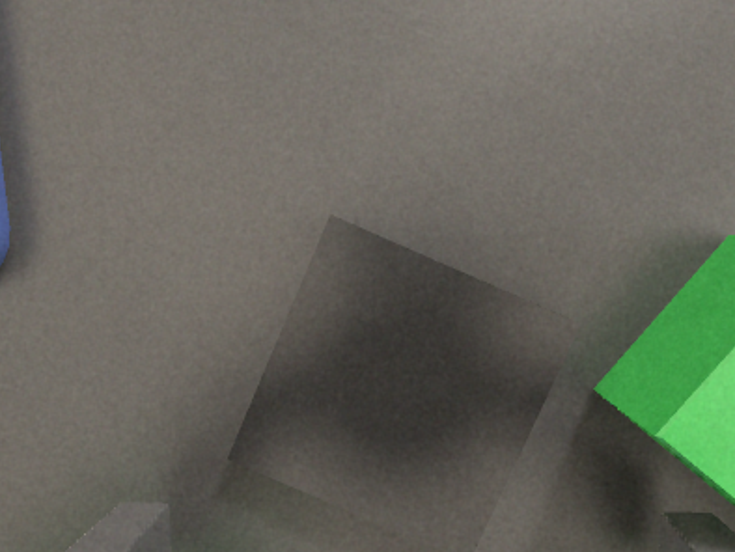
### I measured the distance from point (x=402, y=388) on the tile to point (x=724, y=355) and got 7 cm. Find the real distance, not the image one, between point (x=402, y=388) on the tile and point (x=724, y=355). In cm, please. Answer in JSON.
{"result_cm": 7}

